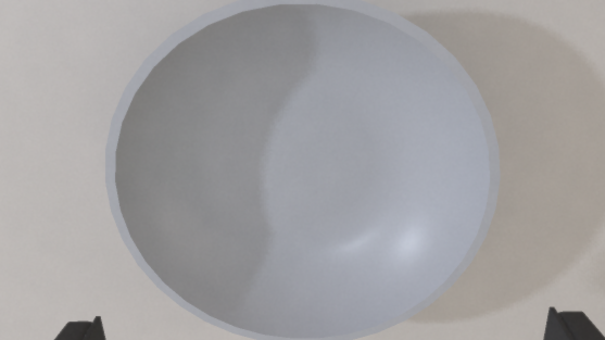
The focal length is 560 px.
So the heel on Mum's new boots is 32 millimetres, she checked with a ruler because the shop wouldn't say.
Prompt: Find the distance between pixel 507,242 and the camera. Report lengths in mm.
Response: I'd say 208 millimetres.

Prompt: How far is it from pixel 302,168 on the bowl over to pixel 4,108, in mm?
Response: My estimate is 102 millimetres.

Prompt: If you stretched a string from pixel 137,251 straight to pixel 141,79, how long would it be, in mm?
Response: About 57 millimetres, straight-line.

